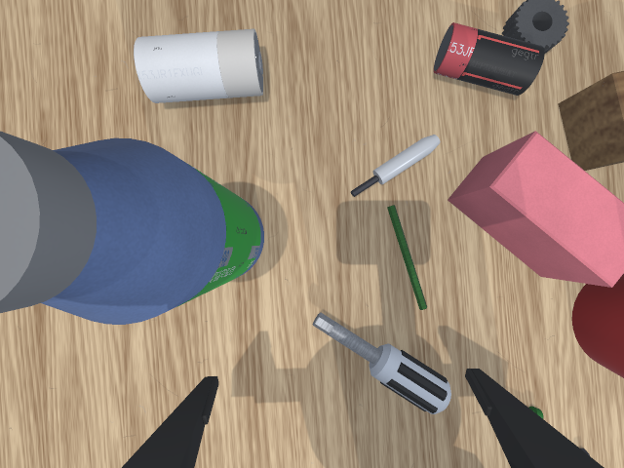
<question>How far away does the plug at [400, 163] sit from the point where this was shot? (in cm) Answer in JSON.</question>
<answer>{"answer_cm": 19.6}</answer>
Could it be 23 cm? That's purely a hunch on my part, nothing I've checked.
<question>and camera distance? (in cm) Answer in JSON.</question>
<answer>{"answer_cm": 19.6}</answer>
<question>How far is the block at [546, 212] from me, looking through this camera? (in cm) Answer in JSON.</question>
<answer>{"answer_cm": 15.5}</answer>
